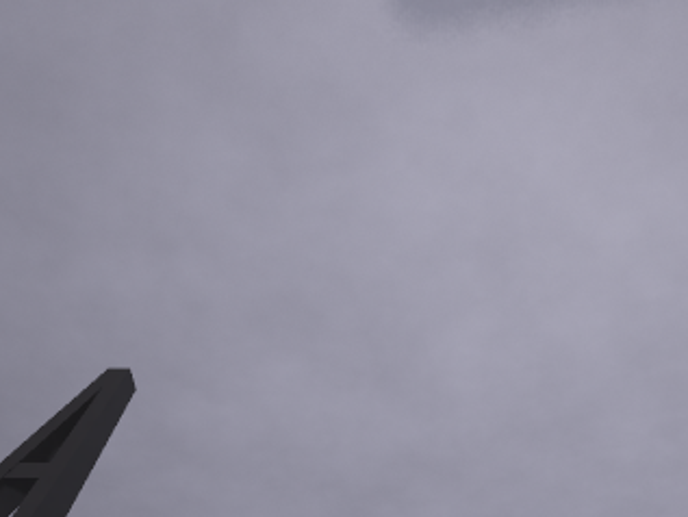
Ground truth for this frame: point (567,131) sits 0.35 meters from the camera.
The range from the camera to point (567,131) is 0.35 meters.
